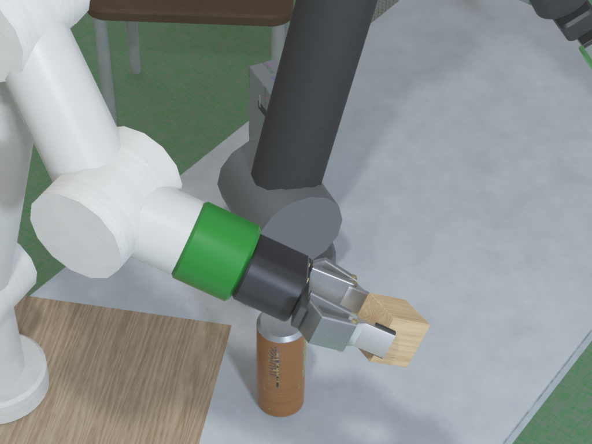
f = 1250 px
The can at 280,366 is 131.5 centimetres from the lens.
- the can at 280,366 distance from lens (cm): 131.5
